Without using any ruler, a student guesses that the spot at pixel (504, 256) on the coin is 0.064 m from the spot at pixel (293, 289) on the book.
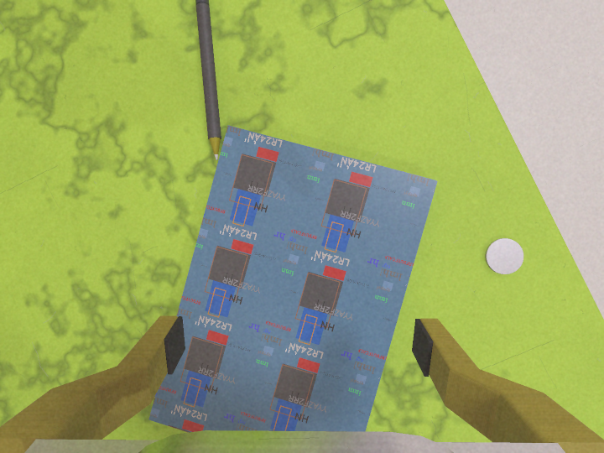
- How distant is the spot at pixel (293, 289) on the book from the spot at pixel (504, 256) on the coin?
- roughly 0.119 m
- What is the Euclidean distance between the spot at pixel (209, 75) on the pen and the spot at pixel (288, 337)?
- roughly 0.156 m
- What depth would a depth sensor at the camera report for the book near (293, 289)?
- roughly 0.198 m
